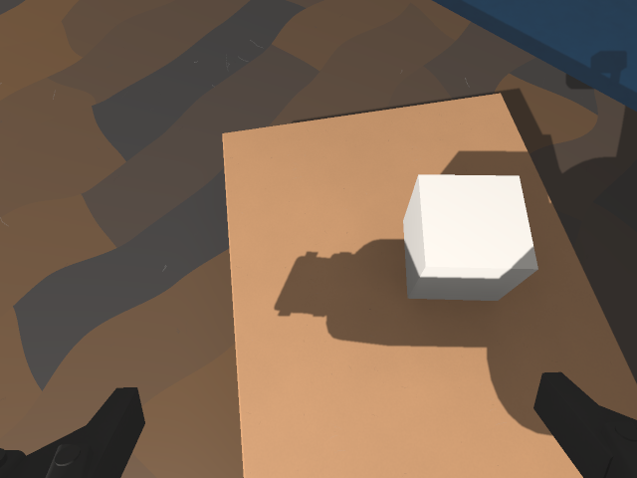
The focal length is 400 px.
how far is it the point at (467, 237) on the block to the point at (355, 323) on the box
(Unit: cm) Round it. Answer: Straight line: 6 centimetres.
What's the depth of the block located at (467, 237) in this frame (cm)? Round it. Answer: 14 centimetres, roughly.
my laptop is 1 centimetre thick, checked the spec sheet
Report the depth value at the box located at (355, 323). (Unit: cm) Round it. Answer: Maybe 17 centimetres.
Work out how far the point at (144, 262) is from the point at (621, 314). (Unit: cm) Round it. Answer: Straight line: 26 centimetres.
